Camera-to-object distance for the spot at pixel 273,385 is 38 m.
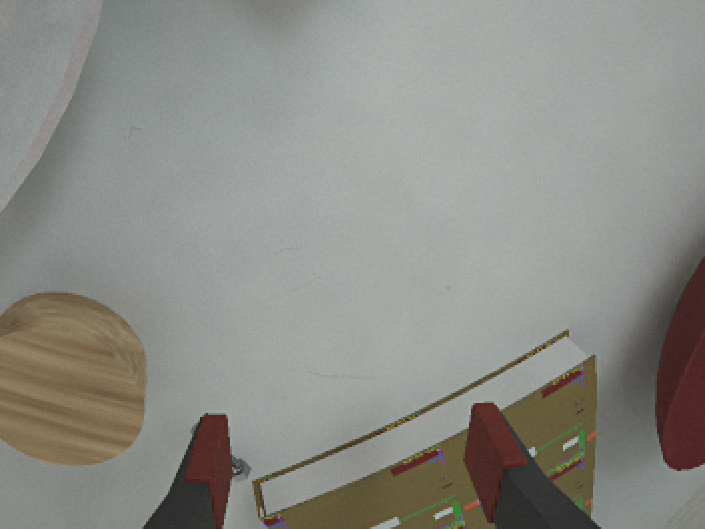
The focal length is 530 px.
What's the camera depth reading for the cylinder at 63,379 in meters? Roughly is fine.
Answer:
0.13 m.
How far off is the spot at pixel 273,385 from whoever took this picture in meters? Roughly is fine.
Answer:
38 m can't be right. It looks like about 0.17 m.
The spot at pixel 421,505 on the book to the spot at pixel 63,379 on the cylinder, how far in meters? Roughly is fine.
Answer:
0.14 m.
